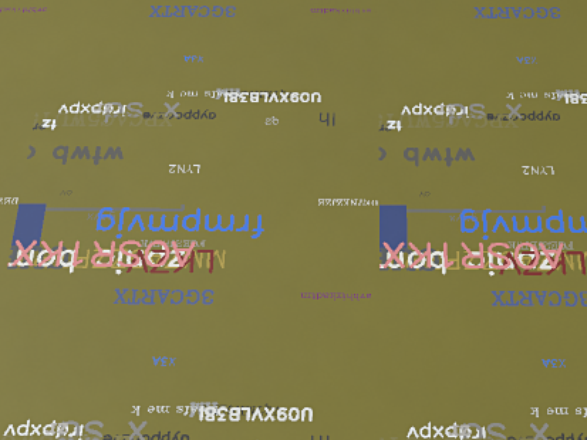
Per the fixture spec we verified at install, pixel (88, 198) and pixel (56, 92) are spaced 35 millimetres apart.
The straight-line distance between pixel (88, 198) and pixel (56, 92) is 35 millimetres.
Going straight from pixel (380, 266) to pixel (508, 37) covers 79 millimetres.
